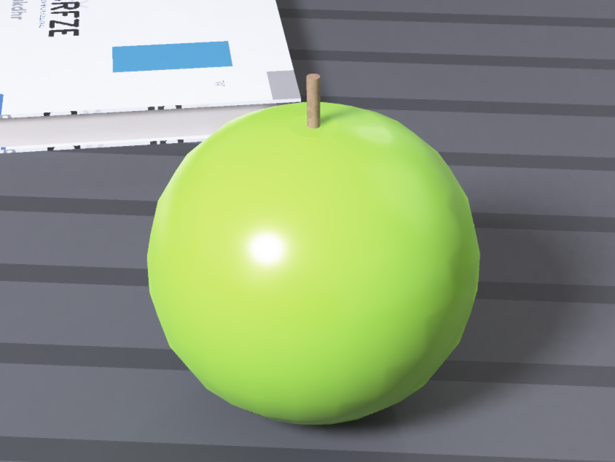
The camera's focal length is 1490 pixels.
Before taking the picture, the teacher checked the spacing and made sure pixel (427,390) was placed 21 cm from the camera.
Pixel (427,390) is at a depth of 21 cm.
